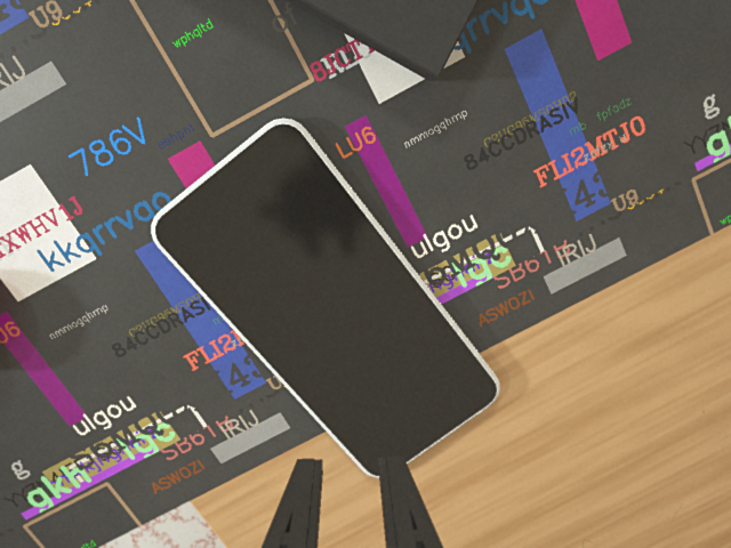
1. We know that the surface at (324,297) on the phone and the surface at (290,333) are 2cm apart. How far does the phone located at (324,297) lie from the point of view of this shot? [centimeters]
It's 22.2 cm away.
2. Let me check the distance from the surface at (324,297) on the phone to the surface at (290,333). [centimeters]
2 cm, going by the figure you gave.
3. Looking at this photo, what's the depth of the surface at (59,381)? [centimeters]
The camera is 23.1 cm from the surface at (59,381).
